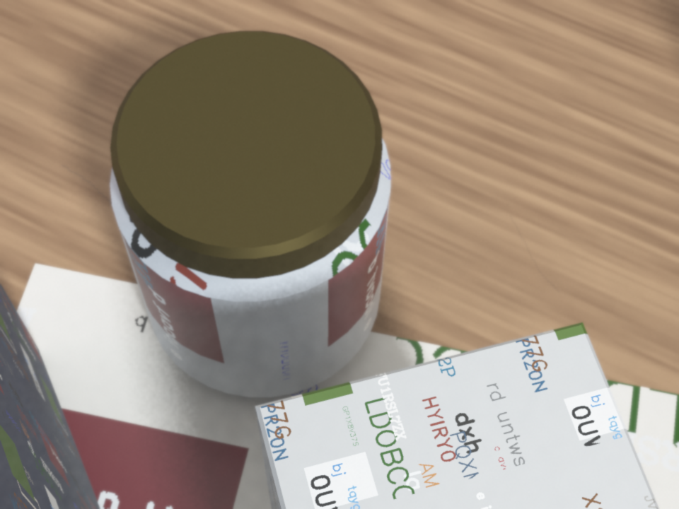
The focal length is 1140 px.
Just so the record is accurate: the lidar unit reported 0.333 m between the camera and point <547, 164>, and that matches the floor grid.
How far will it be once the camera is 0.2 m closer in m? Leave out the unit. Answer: 0.133
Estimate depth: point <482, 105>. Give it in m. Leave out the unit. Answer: 0.342
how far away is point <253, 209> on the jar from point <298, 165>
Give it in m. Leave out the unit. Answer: 0.014
